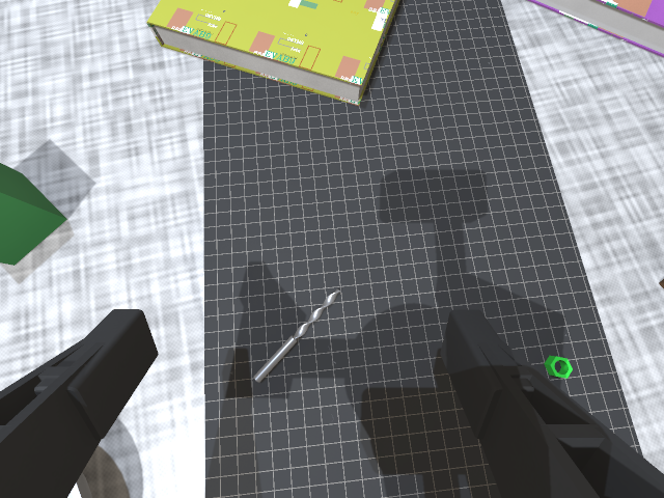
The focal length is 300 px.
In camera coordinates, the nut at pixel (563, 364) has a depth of 16 cm.
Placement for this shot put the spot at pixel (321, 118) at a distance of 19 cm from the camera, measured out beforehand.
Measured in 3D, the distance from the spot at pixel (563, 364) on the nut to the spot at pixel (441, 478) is 8 cm.
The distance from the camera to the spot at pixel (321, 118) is 19 cm.
